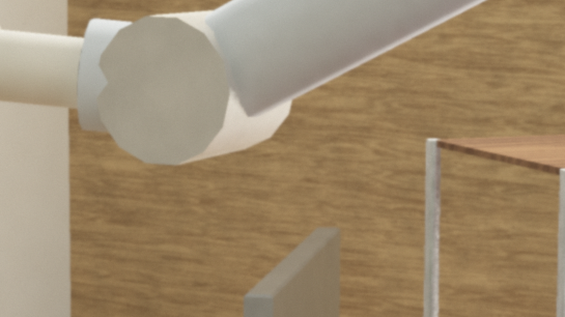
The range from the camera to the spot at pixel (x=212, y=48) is 125 cm.
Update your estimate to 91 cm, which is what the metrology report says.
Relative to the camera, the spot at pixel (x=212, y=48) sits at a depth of 91 cm.
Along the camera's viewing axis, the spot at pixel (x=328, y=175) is 325 cm out.
